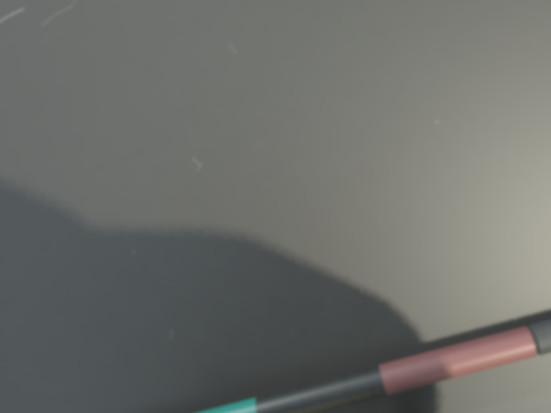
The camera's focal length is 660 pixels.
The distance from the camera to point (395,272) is 15.6 centimetres.
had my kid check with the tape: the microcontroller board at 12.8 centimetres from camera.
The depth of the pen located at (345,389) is 15.5 centimetres.
